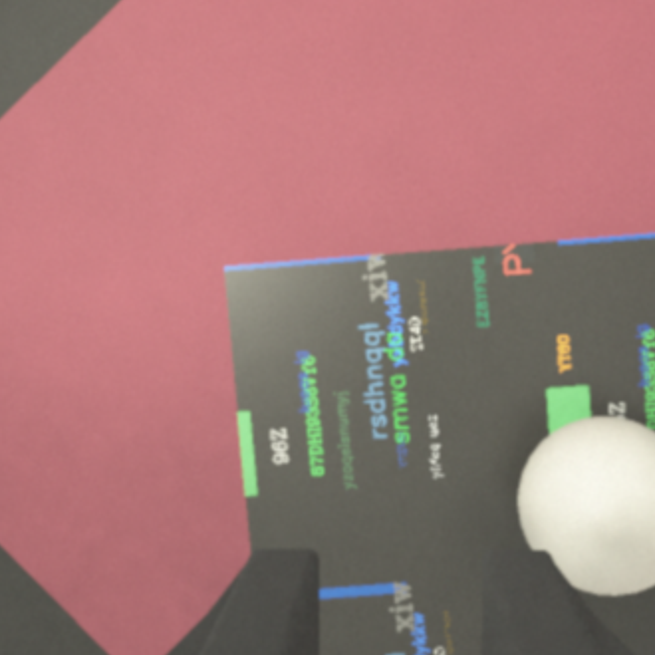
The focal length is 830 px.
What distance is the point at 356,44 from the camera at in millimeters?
260

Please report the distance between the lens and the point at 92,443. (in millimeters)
279

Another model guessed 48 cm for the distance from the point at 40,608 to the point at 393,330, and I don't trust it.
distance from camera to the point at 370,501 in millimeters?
240

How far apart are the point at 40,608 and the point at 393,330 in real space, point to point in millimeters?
155

